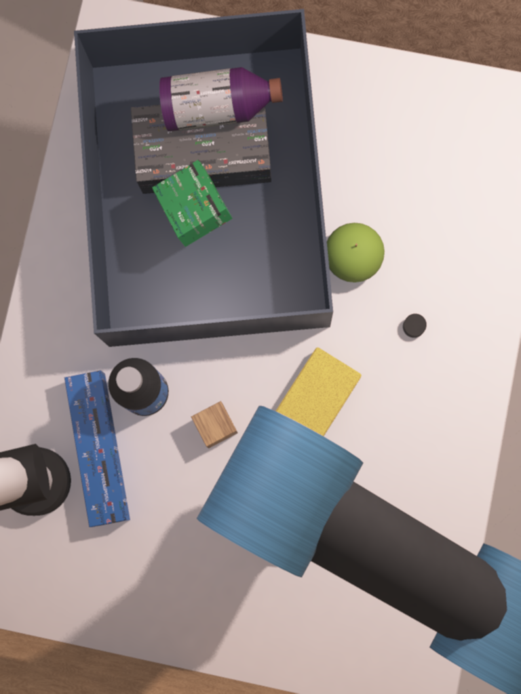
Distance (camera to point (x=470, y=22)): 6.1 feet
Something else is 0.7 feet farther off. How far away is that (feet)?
6.8 feet
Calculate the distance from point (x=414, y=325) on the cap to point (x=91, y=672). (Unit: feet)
2 feet
